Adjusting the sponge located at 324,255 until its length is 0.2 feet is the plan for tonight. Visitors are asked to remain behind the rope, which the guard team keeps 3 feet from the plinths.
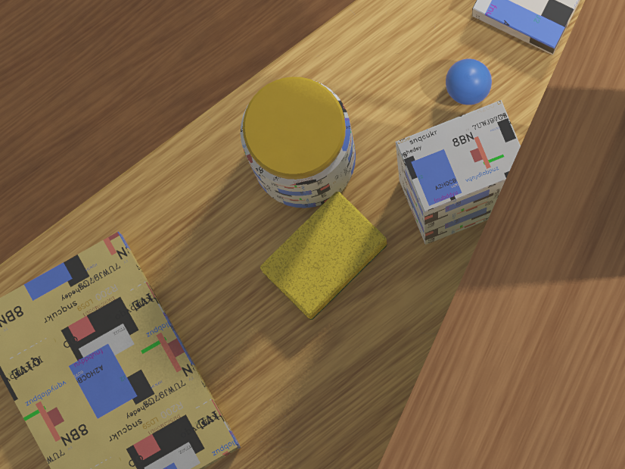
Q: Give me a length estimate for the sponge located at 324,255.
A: ~0.3 feet
